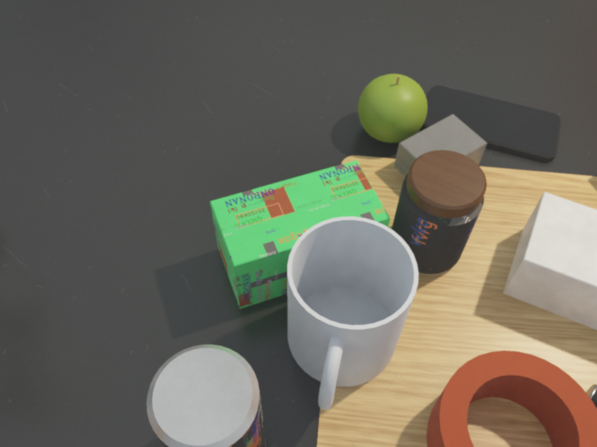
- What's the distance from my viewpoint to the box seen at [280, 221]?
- 47.8cm.
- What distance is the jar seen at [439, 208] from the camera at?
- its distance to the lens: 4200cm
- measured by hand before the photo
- That 4200cm doesn't fit this picture. I'd estimate 45.5cm.
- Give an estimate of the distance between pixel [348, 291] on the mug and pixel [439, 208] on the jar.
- 11.6cm.
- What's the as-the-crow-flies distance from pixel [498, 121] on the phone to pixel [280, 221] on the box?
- 29.9cm.
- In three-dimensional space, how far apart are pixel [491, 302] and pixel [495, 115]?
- 22.8cm.
